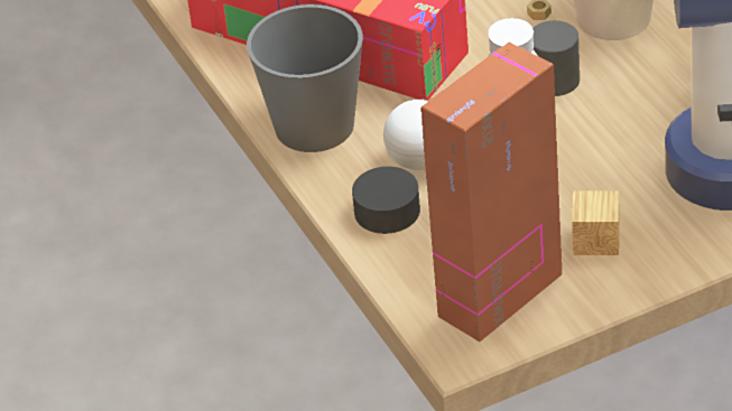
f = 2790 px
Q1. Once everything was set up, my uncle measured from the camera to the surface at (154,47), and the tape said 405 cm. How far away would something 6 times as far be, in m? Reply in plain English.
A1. It works out to 24.3 metres.

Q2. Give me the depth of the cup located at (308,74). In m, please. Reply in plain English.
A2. The camera is 2.47 metres from the cup located at (308,74).

